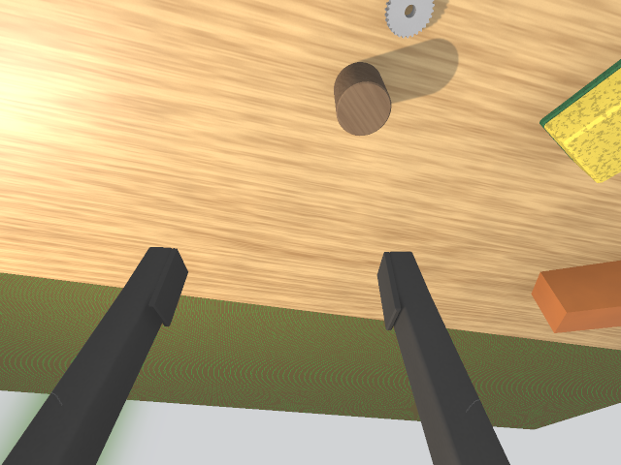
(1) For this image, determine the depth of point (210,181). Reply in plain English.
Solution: 10.9 inches from the camera.
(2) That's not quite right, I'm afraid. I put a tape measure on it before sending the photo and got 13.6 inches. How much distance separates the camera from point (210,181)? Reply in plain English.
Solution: 13.6 inches from the camera.
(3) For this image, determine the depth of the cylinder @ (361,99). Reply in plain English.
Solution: 9.1 inches from the camera.
